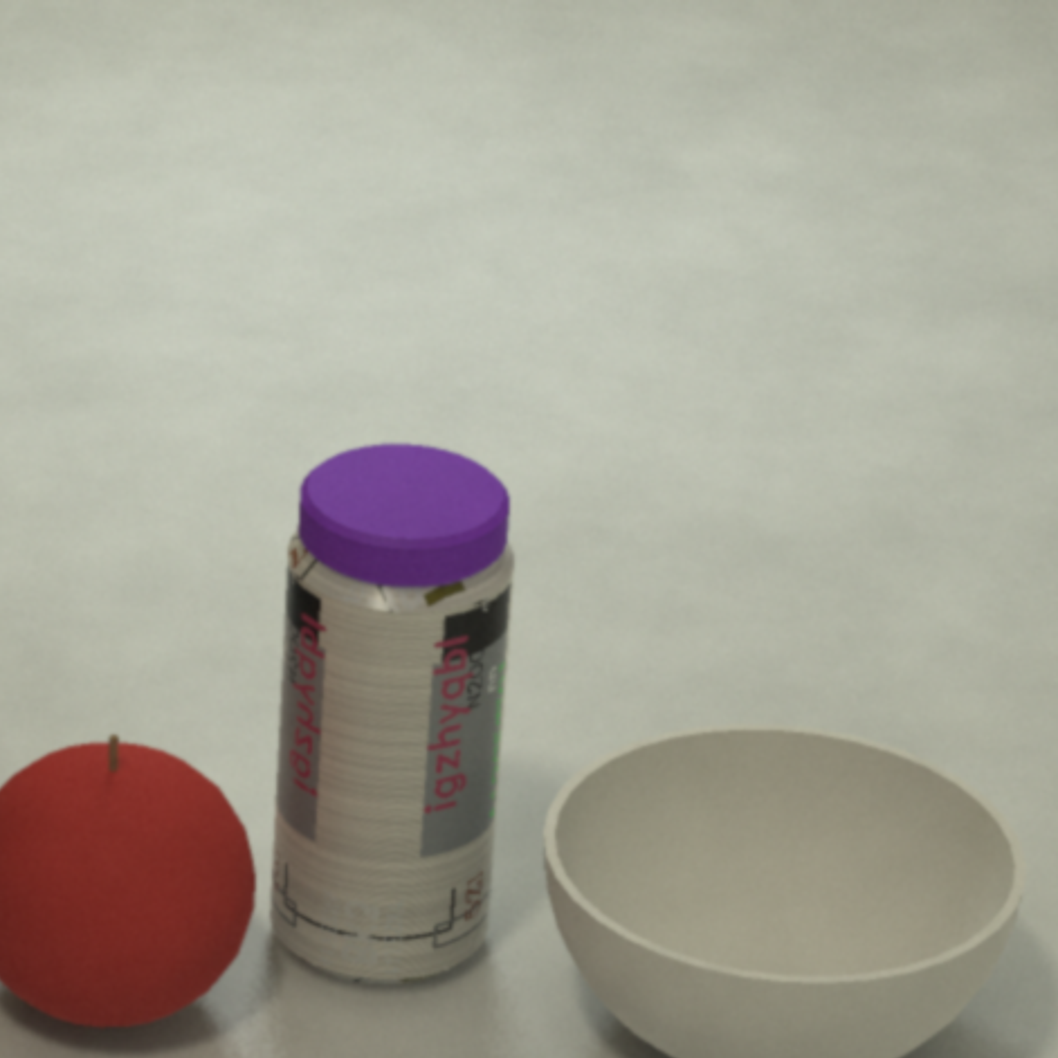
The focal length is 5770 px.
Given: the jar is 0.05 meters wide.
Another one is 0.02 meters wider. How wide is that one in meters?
0.07 meters

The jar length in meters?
0.13 meters

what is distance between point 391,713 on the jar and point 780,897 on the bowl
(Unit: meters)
0.12 meters

